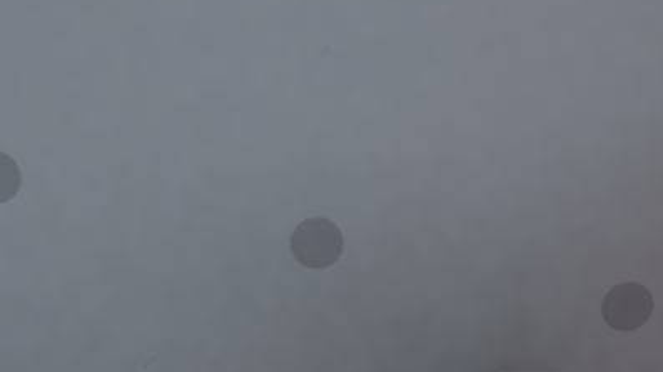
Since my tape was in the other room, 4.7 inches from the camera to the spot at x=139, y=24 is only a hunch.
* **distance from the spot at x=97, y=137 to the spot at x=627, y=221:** 2.9 inches
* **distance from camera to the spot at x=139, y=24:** 3.6 inches
